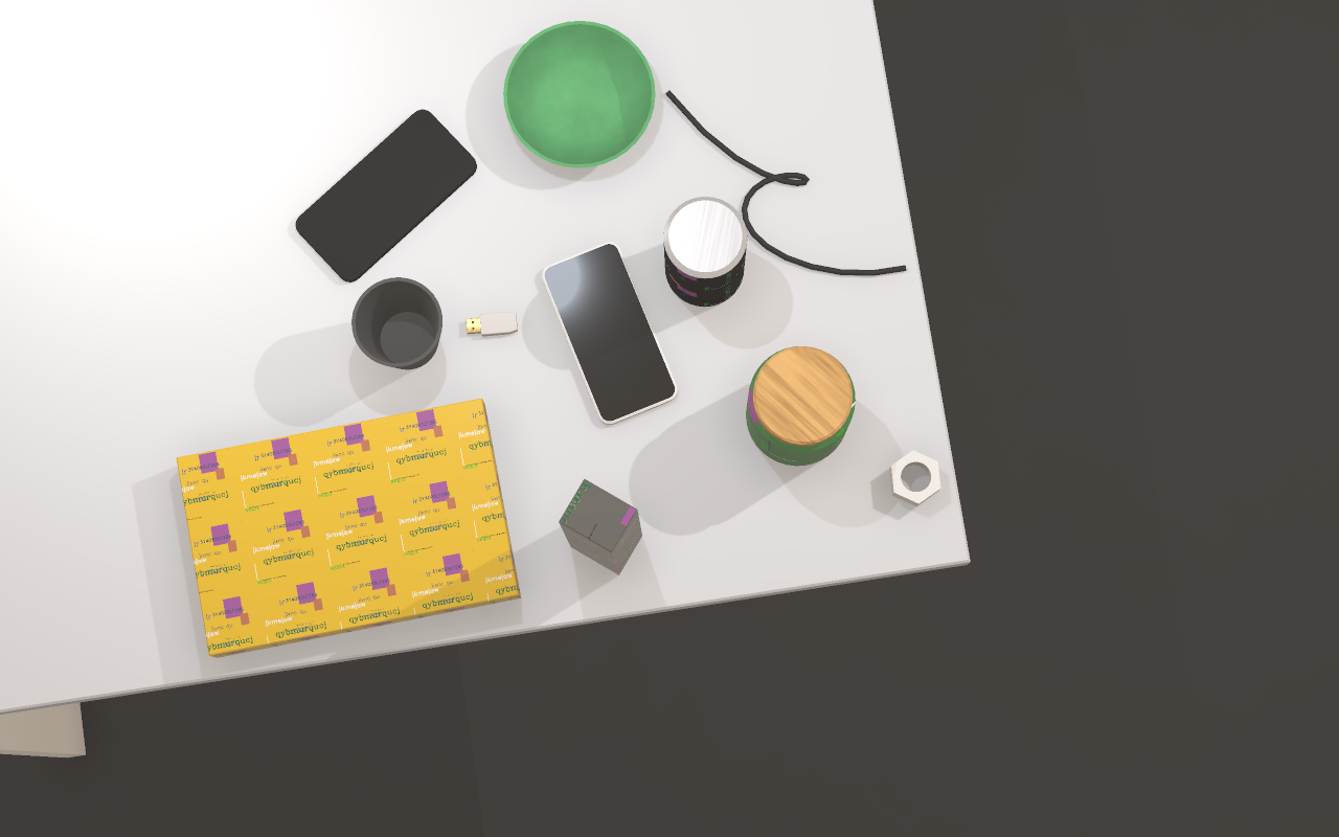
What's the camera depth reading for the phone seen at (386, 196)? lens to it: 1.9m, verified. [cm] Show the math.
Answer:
Depth = 190.0 cm (given)
There's nothing to calculate: the depth is 190.0 cm.
